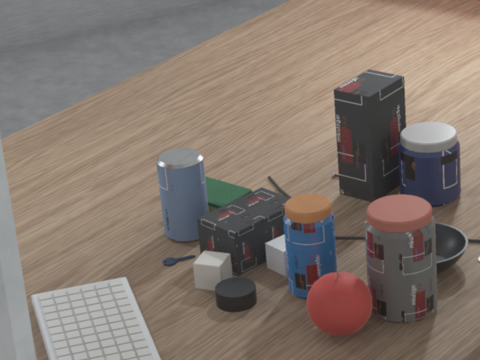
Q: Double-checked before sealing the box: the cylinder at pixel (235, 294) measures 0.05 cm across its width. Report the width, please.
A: Roughly 0.05m. The 0.05 cm figure must have the wrong number or unit.
